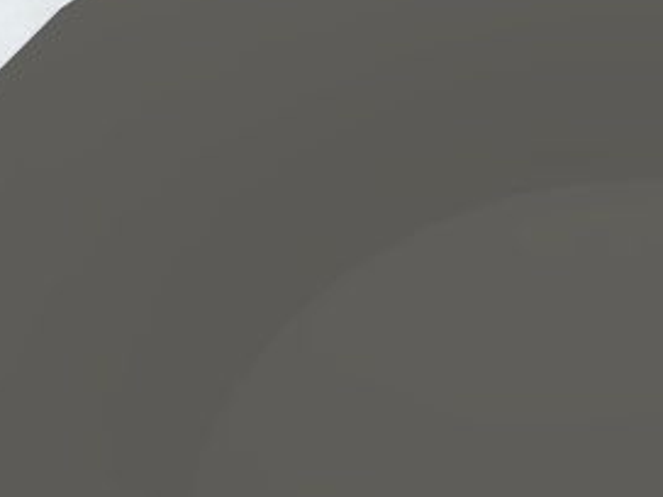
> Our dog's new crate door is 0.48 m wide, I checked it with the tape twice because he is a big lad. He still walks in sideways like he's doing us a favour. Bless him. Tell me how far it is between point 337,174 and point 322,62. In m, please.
0.019 m
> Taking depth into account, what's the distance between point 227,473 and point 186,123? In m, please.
0.062 m
